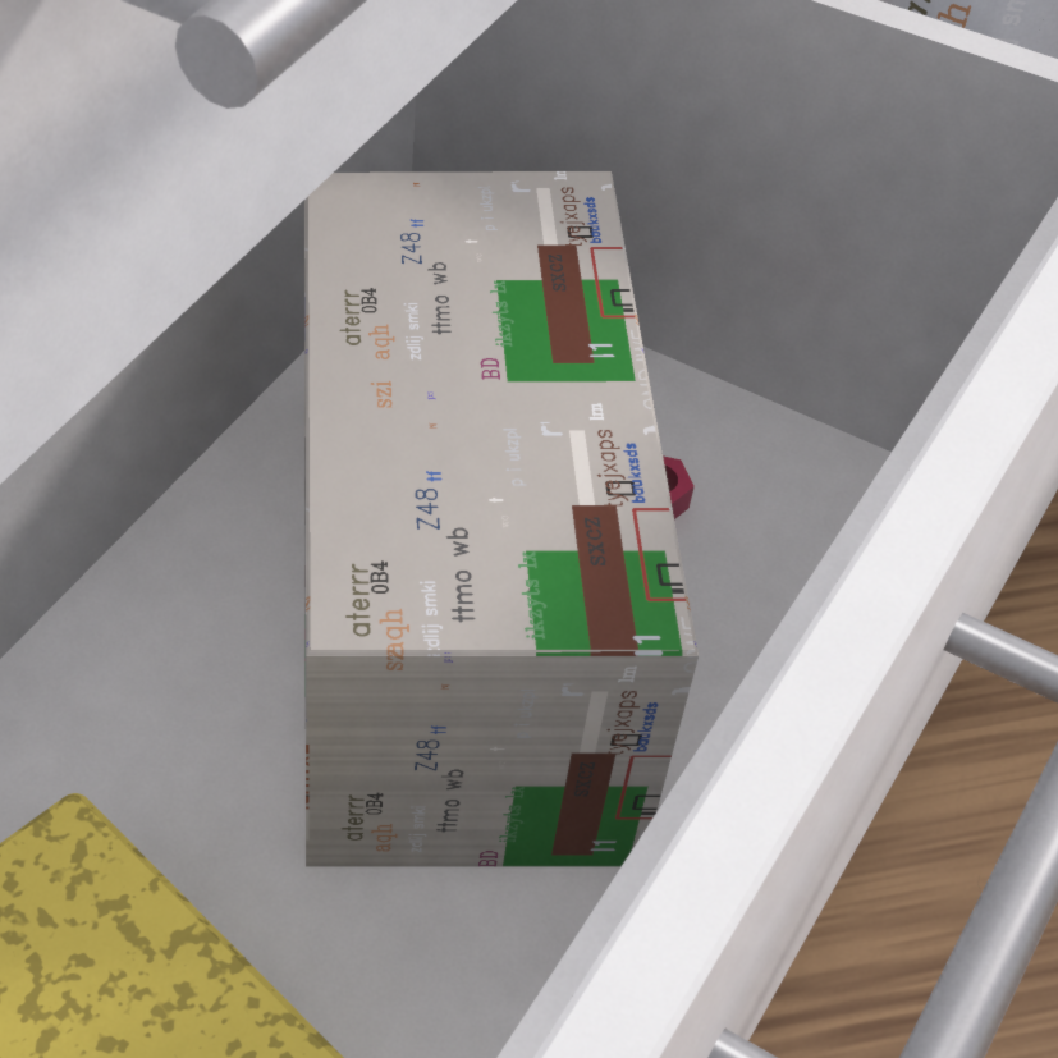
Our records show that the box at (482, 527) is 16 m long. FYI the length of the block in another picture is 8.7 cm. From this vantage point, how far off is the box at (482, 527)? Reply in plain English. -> Close to 35.2 cm.
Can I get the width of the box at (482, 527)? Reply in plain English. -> Probably around 7.2 cm.
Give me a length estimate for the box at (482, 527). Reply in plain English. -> About 15.9 cm, going by the photo. Is 16 m a typo?
